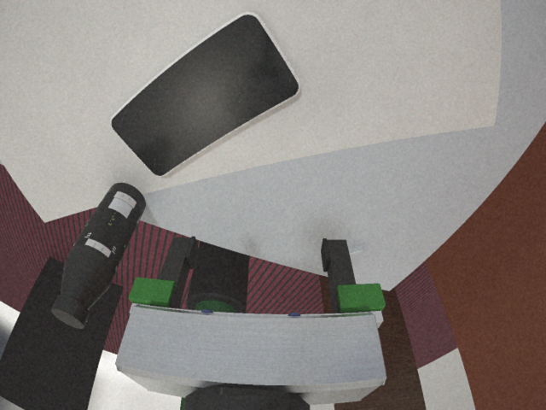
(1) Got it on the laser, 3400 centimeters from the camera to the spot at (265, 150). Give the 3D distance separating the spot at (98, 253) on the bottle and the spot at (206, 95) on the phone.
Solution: 15.3 centimeters
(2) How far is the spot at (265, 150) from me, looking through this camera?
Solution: That 3400 centimeters doesn't fit this picture. I'd estimate 23.5 centimeters.
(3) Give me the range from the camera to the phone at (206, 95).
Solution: 19.4 centimeters
